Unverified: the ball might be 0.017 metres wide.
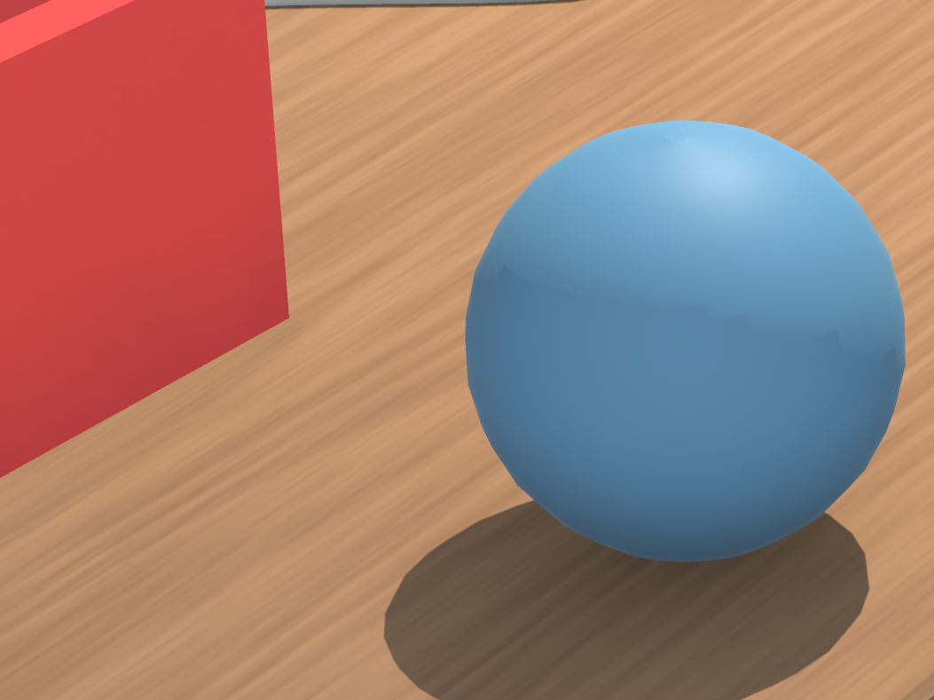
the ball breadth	0.072 metres
